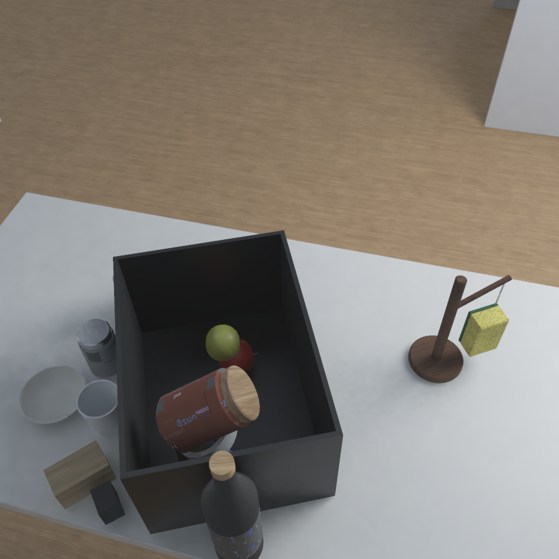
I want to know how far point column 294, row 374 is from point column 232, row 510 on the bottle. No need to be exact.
About 0.4 m.

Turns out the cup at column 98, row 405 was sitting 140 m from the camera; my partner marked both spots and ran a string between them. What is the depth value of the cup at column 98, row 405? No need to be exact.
Roughly 1.08 m. The 140 m figure must have the wrong number or unit.

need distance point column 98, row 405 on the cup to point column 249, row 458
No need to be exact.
About 0.37 m.

